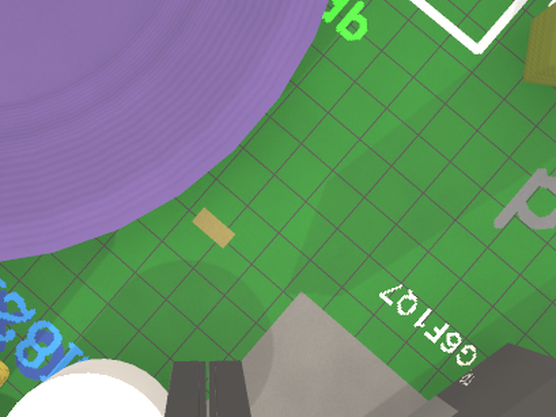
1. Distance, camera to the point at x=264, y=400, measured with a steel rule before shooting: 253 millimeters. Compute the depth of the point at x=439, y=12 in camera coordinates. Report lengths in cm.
In camera coordinates, the point at x=439, y=12 has a depth of 27.3 centimeters.
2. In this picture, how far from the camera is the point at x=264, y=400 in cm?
The point at x=264, y=400 is at a depth of 25.3 centimeters.
